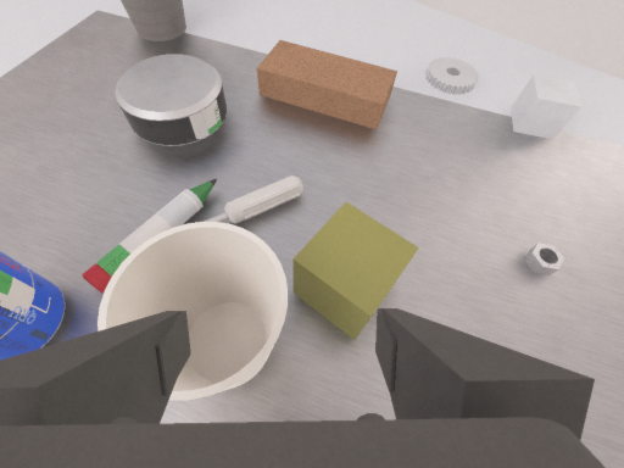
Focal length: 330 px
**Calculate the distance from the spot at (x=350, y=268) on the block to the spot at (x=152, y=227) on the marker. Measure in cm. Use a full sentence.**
From the spot at (x=350, y=268) on the block to the spot at (x=152, y=227) on the marker it is 13.6 centimeters.

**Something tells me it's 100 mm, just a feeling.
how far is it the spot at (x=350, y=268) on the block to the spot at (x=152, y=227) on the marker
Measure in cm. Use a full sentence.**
The segment joining the spot at (x=350, y=268) on the block and the spot at (x=152, y=227) on the marker has a length of 13.6 centimeters.

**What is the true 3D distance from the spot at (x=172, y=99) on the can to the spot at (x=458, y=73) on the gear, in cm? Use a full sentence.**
Measured point to point, the spot at (x=172, y=99) on the can and the spot at (x=458, y=73) on the gear are 28.8 centimeters apart.

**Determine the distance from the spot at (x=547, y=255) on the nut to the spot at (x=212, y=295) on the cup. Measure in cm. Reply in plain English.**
Straight-line distance, the spot at (x=547, y=255) on the nut to the spot at (x=212, y=295) on the cup: 23.5 centimeters.

